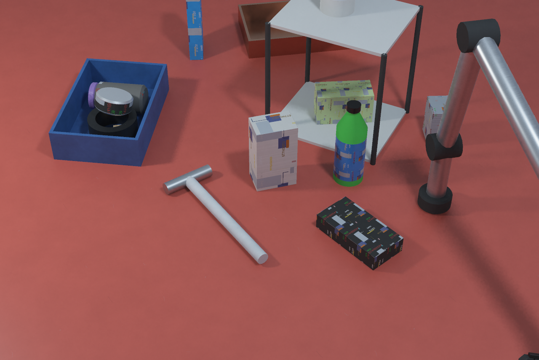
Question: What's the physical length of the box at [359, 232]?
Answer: Approximately 0.17 metres

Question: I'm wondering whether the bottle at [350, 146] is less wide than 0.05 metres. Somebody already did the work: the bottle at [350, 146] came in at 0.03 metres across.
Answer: Yes

